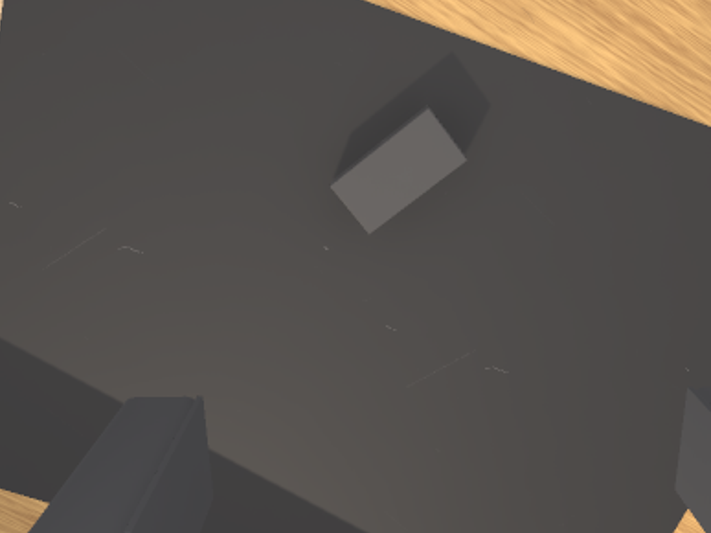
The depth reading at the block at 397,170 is 353mm.
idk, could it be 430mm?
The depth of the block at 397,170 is 353mm.
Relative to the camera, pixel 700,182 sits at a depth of 361mm.
